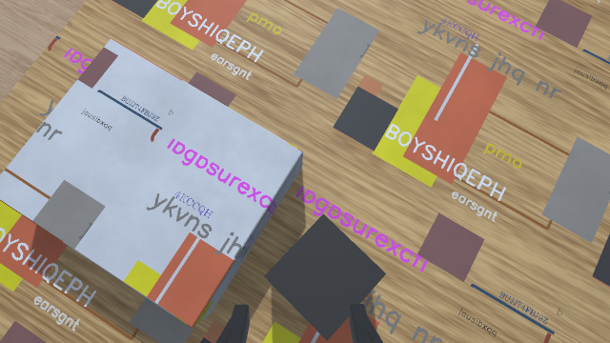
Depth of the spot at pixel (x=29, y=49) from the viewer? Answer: 104.1cm.
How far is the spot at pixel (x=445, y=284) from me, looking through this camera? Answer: 28.3cm.
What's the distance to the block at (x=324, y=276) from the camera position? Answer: 22.8cm.
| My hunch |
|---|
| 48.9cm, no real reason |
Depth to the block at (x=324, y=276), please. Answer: 22.8cm.
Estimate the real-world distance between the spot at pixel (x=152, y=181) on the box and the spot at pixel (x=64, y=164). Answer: 6.3cm.
